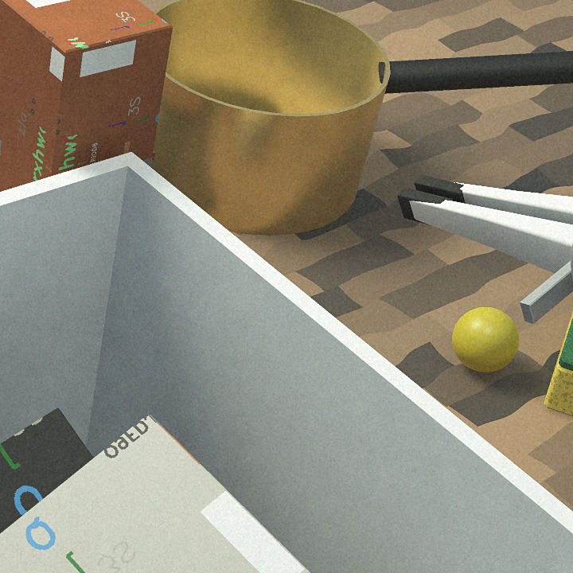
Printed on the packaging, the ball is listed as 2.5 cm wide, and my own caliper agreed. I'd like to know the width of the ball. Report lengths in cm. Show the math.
True span = 2.5 cm (as stated)
Answer: 2.5 cm
